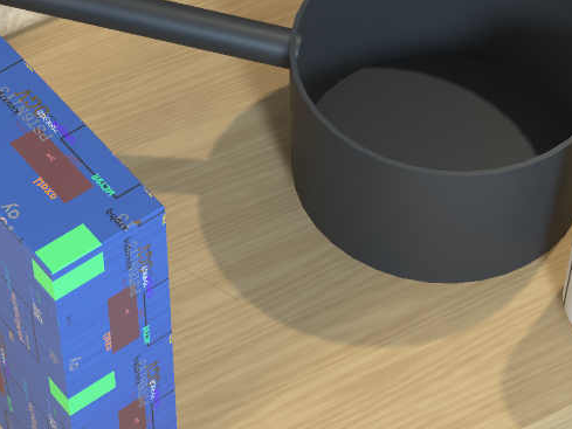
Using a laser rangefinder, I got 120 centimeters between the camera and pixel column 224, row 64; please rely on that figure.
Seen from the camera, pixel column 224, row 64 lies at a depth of 120 centimeters.
